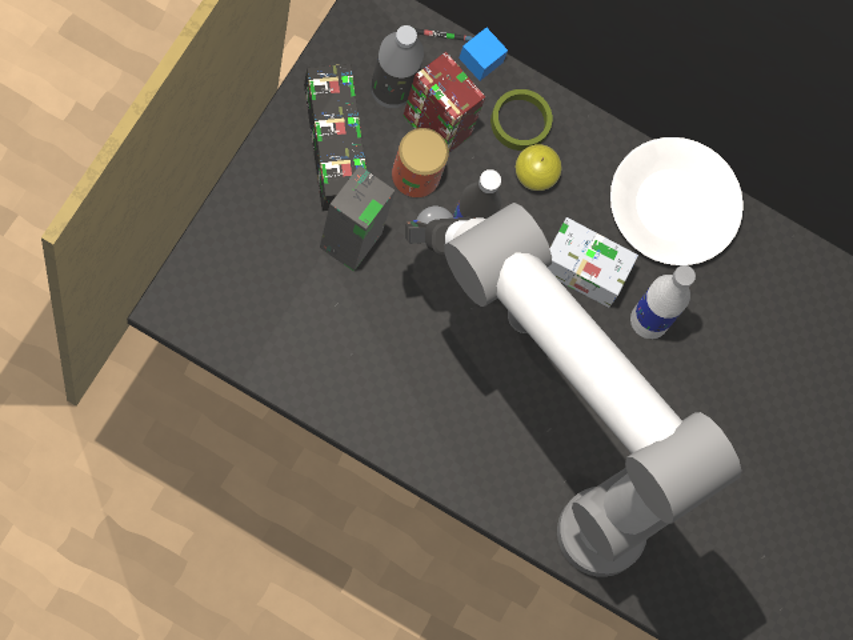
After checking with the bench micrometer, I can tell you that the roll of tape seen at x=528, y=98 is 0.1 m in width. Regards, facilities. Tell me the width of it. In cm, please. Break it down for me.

Actual size: about 10.0 cm, as given
Answer: 10.0 cm
